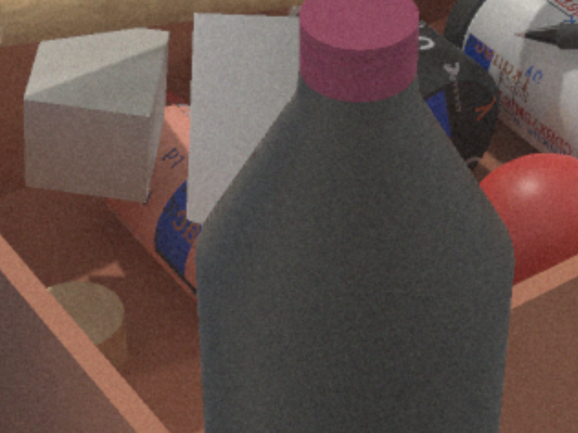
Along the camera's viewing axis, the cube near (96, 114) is 77.2 centimeters out.
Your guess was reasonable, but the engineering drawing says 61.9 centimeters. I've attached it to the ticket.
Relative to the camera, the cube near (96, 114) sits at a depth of 61.9 centimeters.
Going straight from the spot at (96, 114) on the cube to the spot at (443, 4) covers 23.6 centimeters.
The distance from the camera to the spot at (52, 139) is 63 centimeters.
